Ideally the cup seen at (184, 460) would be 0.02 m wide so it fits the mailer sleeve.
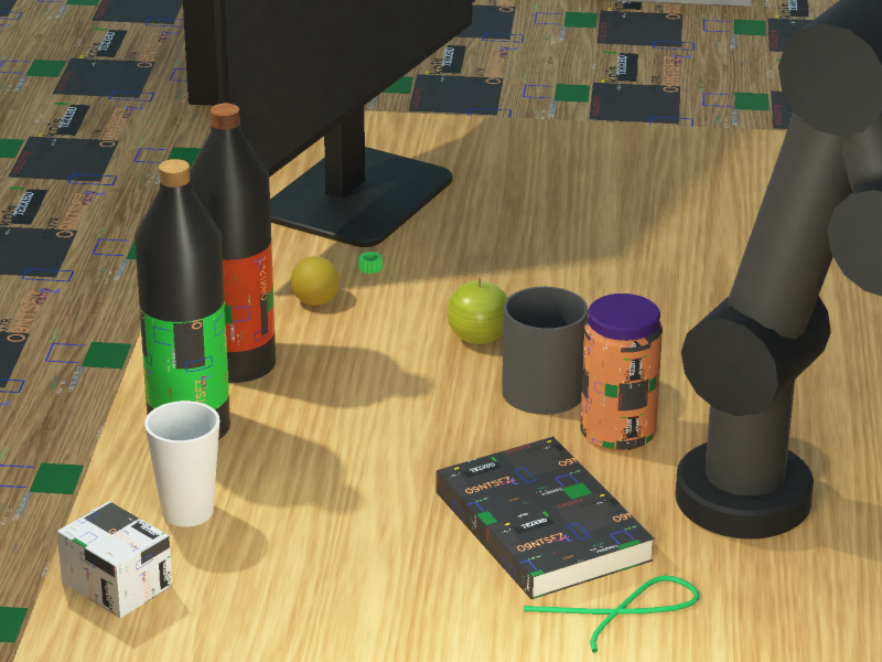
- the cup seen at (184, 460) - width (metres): 0.06
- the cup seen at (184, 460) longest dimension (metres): 0.12
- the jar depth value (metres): 2.5
